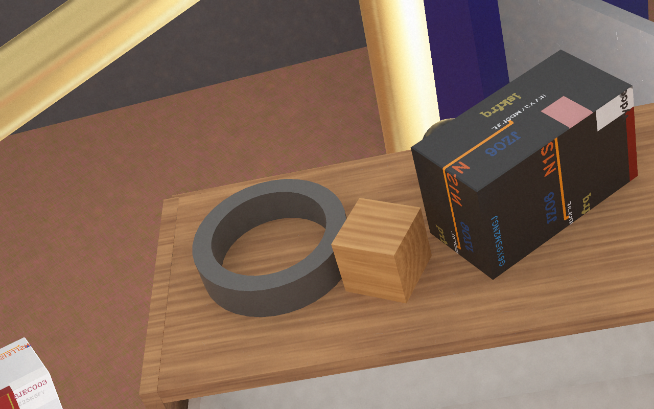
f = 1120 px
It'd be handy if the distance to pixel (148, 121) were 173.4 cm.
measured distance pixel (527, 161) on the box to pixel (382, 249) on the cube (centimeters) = 9.8
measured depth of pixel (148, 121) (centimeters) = 332.3
